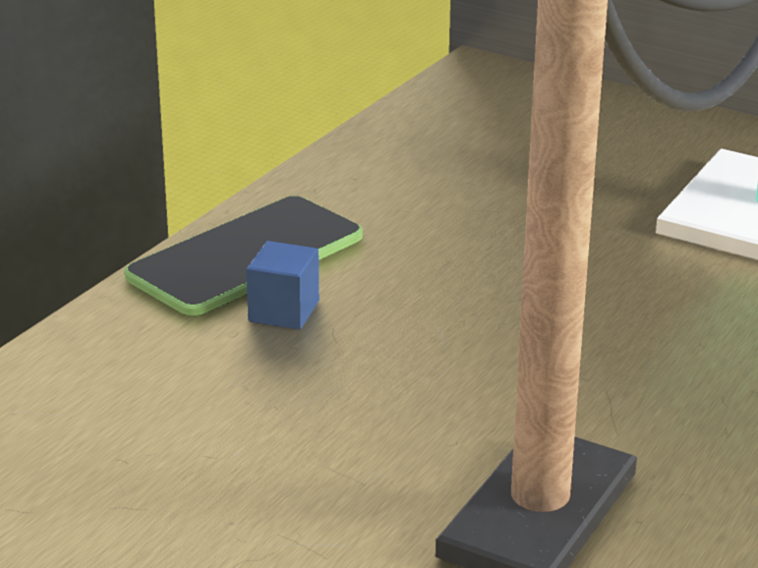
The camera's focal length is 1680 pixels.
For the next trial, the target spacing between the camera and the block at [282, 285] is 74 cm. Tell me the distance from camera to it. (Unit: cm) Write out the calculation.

Real span ≈ 4.5 cm
Edge pixels: (247, 279), (318, 290)
Apparent span = √((318 - 247)² + (290 - 279)²) = 72 px
Distance = focal length × real span / apparent span = 1680 × 4.5 / 72 = 105.0 cm
